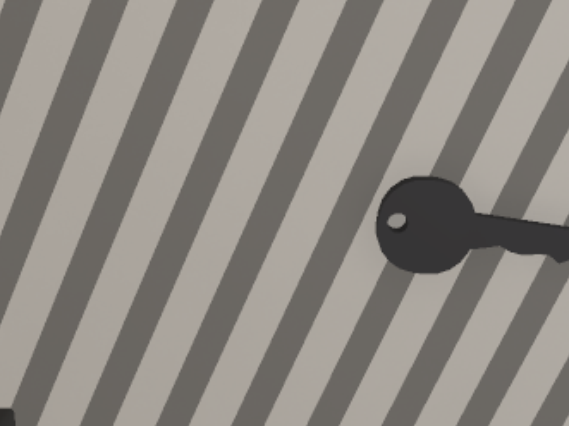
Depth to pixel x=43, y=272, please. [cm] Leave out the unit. 19.8
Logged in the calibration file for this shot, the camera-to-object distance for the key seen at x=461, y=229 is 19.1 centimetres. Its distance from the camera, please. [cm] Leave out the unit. 19.1
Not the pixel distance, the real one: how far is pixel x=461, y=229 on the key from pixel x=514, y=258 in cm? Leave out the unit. 1.4
